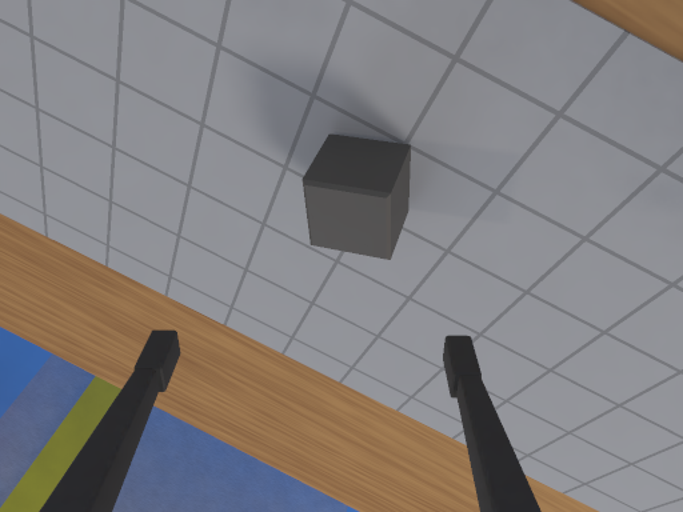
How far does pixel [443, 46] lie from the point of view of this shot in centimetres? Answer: 18
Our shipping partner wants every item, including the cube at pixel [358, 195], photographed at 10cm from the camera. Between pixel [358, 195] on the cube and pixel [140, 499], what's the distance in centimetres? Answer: 139
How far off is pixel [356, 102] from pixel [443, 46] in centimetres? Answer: 4
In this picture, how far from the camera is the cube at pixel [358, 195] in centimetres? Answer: 20
